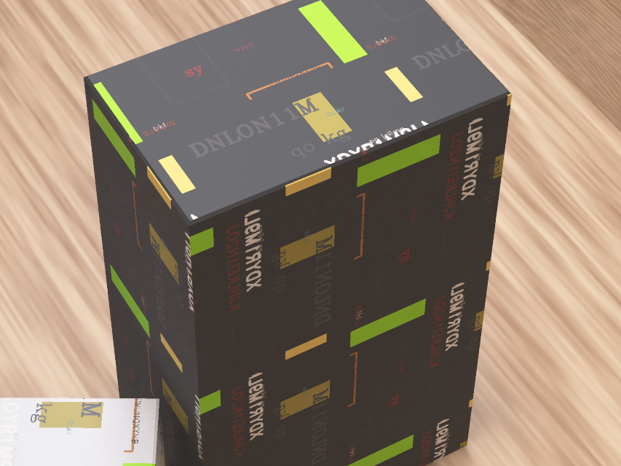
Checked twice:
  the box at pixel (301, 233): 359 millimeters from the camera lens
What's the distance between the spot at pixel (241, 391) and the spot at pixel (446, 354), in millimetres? 57 millimeters
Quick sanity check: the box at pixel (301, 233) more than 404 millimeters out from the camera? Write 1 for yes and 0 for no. 0
